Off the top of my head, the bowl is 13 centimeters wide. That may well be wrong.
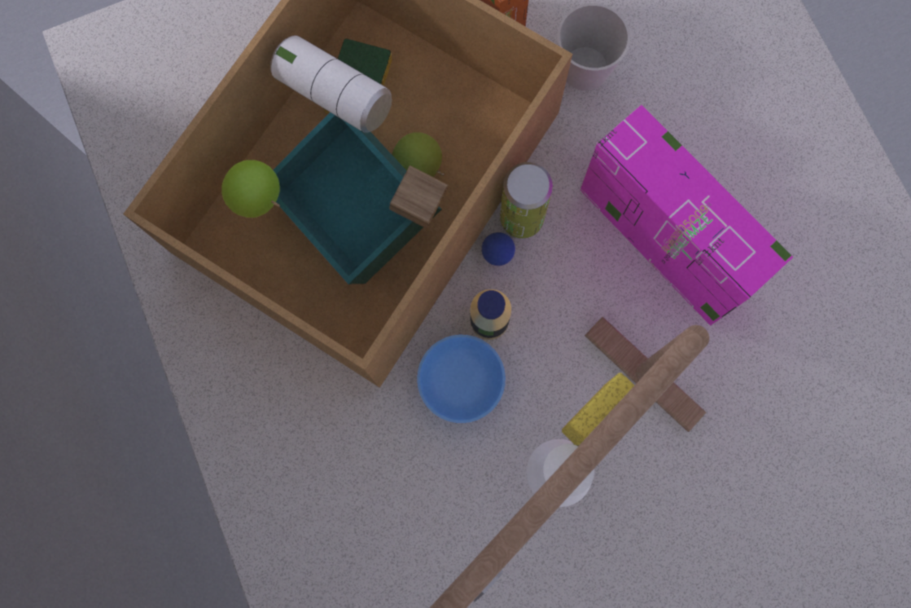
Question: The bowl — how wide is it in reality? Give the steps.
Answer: Distance from the camera: about 114.4 cm
Endpoints: (417, 378), (505, 378)
Apparent size = 505 - 417 = 88 px
Focal length: about 1000 px
Actual size = distance from the camera * apparent size / focal length = 114.4 * 88 / 1000 = 10.1 cm
